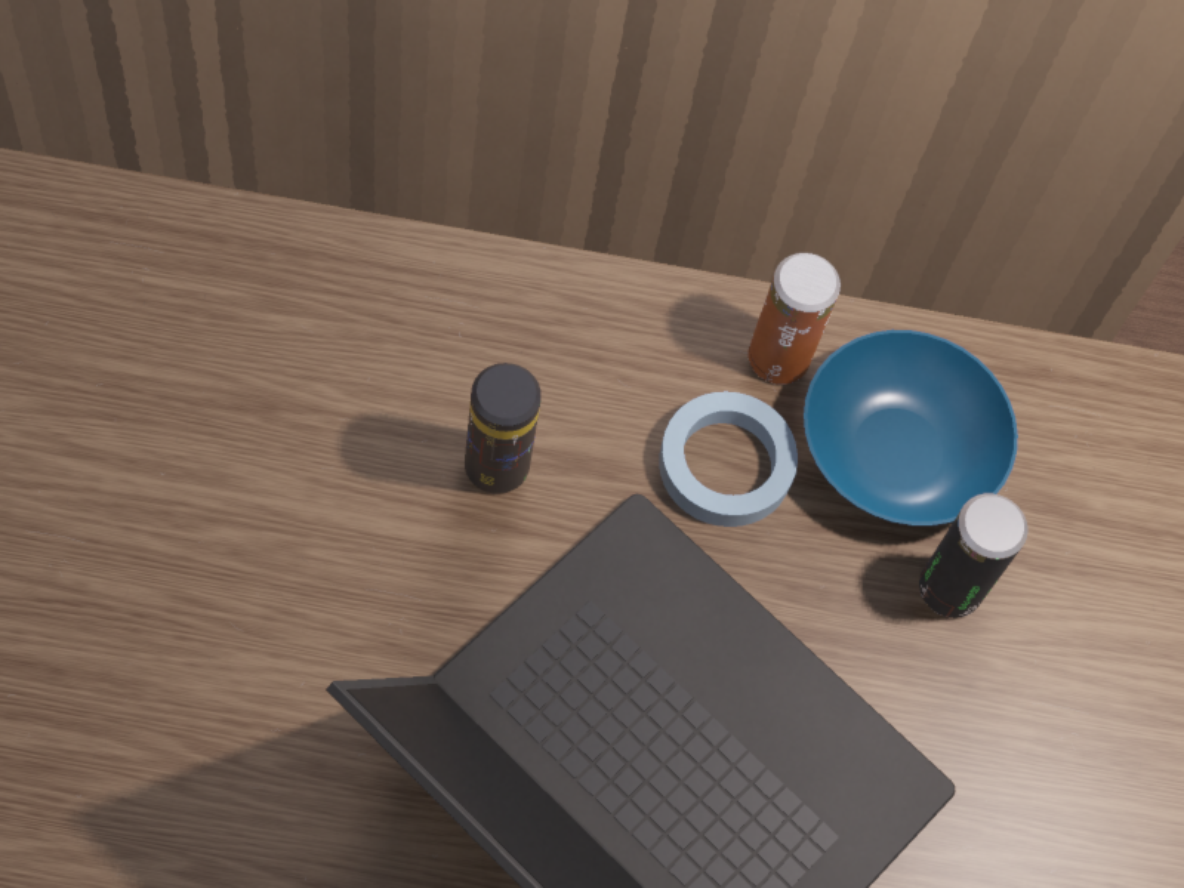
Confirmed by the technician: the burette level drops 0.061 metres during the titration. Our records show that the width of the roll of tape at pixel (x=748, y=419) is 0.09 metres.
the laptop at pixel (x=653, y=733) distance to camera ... 1.31 metres
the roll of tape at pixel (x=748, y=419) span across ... 0.09 metres
